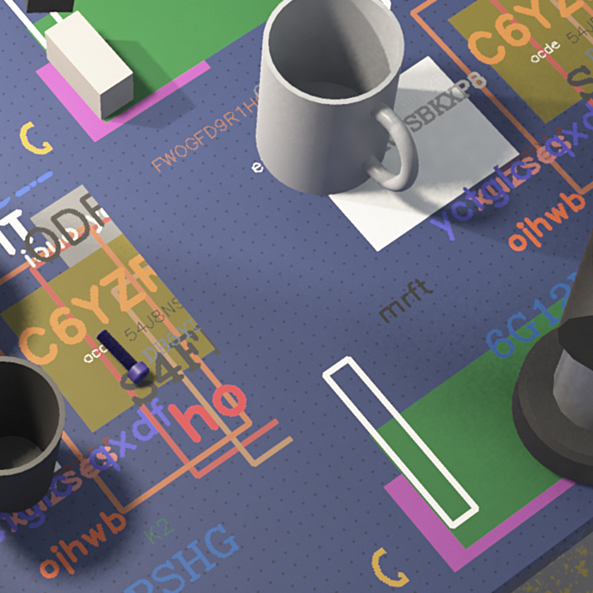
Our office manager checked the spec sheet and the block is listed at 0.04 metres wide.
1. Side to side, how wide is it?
0.04 metres
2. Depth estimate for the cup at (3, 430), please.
About 1.53 metres
